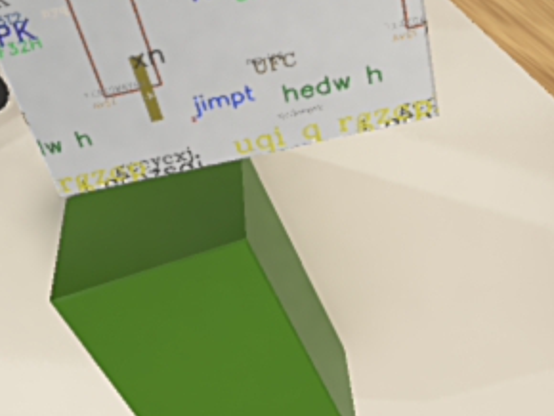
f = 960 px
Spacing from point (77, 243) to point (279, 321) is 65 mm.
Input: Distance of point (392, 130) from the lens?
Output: Roughly 298 mm.
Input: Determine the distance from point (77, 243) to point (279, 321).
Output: 65 mm.
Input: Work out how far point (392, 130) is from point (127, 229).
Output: Roughly 87 mm.
